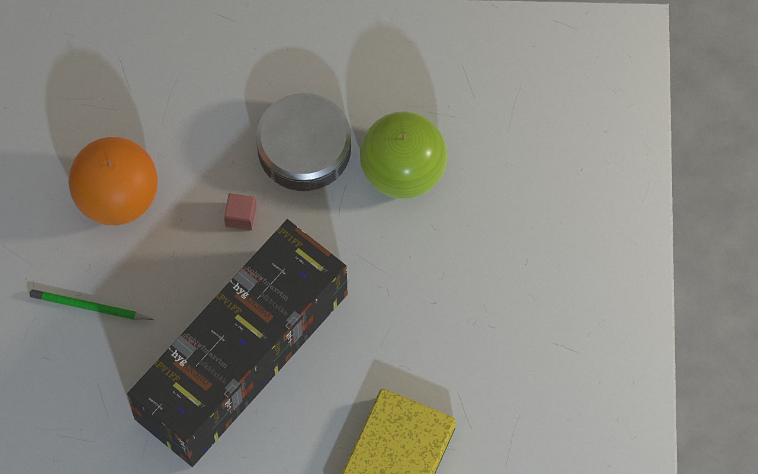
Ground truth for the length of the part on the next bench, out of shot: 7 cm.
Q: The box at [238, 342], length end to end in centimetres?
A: 22 cm.
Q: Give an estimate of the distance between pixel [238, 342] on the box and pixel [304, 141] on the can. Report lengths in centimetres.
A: 21 cm.
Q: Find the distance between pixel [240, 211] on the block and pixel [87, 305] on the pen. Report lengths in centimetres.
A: 16 cm.
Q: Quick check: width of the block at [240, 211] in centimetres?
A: 3 cm.
